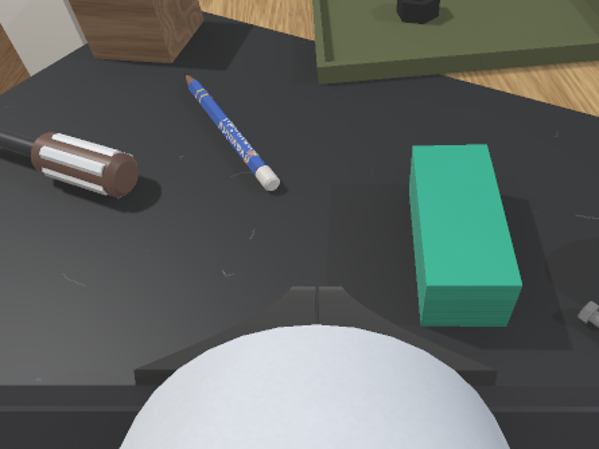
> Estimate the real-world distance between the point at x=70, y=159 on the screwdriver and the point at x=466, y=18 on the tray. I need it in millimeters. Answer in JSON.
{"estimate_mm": 265}
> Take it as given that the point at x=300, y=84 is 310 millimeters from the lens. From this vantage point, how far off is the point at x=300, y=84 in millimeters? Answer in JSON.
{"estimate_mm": 310}
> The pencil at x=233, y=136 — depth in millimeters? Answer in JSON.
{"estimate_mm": 270}
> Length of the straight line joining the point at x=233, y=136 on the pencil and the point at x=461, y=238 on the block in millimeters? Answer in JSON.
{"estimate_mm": 137}
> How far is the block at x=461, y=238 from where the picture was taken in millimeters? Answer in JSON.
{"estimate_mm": 184}
